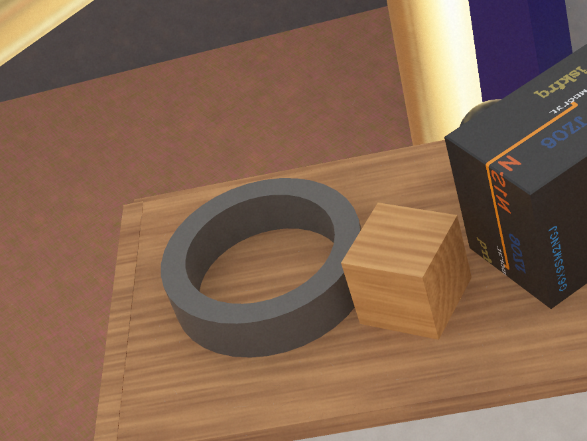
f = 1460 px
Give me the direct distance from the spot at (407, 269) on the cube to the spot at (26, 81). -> 2.855 meters
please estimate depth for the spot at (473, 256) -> 0.712 meters
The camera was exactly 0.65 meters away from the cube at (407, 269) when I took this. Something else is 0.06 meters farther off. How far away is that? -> 0.71 meters
